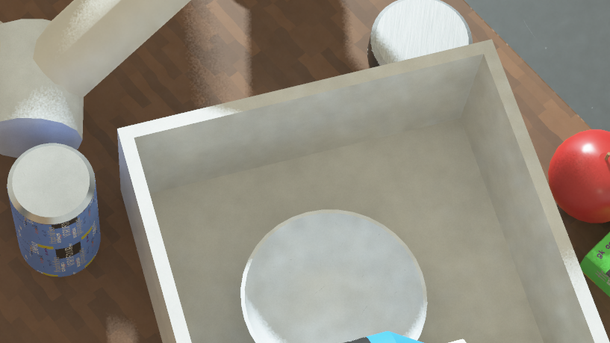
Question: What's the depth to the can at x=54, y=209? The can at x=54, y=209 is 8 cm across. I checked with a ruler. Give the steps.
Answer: Actual span ≈ 8.0 cm (from the question)
Opposite edges: (13, 214), (97, 205)
Span in pixels = √((97 − 13)² + (214 − 205)²) = 84 px
Focal length ≈ 1730 px
Depth = focal length × actual span ÷ span in pixels = 1730 × 8.0 ÷ 84 = 164.8 cm
